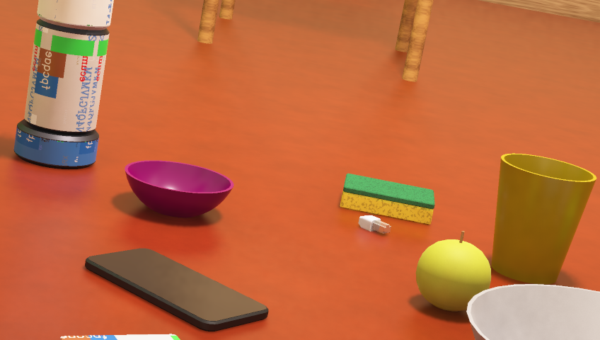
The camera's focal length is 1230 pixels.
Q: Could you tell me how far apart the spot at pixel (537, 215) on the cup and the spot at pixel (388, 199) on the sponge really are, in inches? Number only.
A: 7.9
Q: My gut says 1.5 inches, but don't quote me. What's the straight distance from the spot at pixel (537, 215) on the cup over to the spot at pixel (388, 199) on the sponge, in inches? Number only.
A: 7.9
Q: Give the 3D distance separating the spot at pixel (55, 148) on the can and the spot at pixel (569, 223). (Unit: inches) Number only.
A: 20.3
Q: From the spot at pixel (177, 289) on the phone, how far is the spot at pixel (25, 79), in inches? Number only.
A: 30.4
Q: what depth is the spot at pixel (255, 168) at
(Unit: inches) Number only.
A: 55.1
